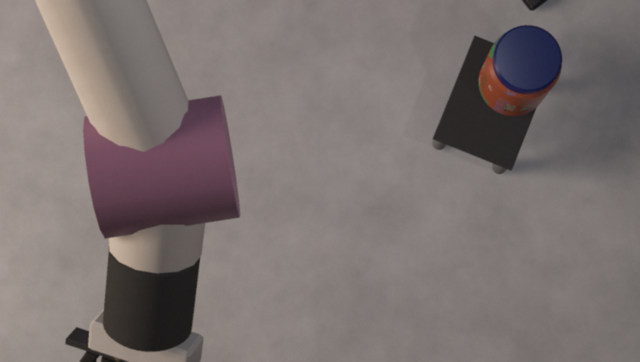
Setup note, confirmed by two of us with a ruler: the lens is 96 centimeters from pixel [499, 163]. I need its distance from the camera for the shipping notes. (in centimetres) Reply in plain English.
The distance from the camera to pixel [499, 163] is 96 centimeters.
